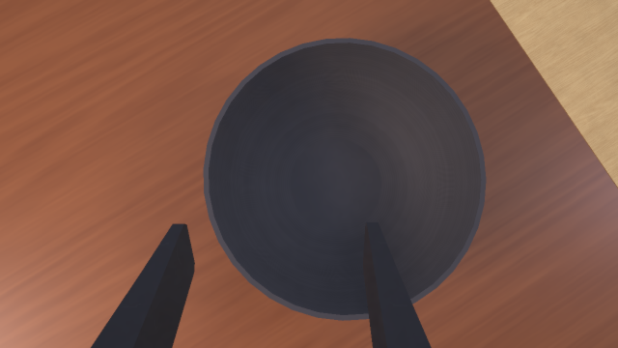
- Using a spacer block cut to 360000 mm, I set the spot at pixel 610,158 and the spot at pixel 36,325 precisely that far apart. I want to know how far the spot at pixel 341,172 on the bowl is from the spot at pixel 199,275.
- roughly 123 mm
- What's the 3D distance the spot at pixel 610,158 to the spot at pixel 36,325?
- Roughly 1375 mm. The 360000 mm figure must have the wrong number or unit.
